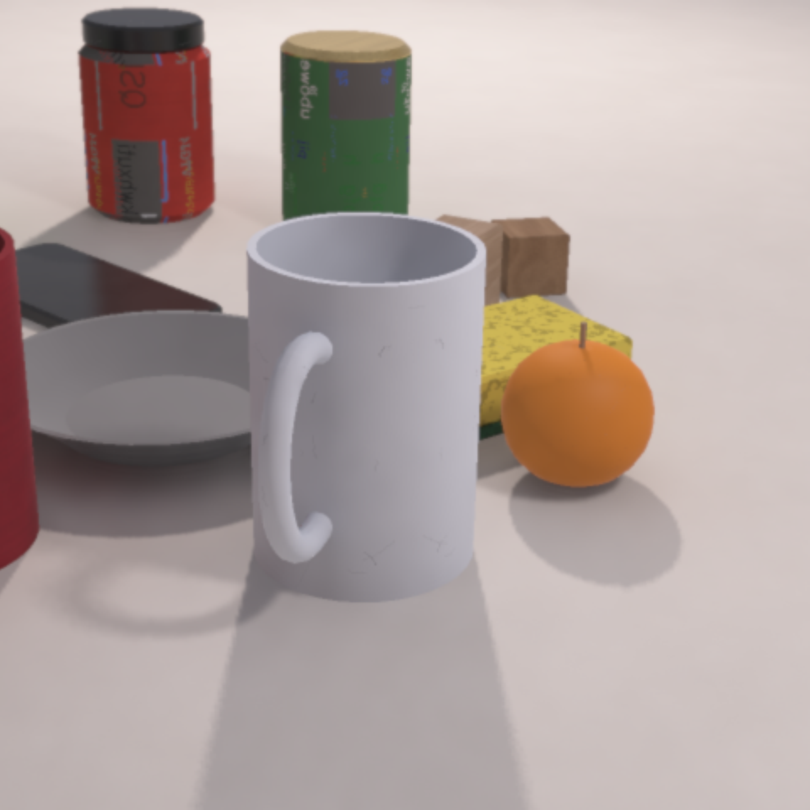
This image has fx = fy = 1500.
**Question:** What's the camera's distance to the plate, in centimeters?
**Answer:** Its depth is about 65.4 centimetres.

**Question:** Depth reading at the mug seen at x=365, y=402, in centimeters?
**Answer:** Somewhere near 47.7 centimetres.

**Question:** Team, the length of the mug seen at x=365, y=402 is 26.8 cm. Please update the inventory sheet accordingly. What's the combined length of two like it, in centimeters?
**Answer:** That comes to 53.6 centimetres.

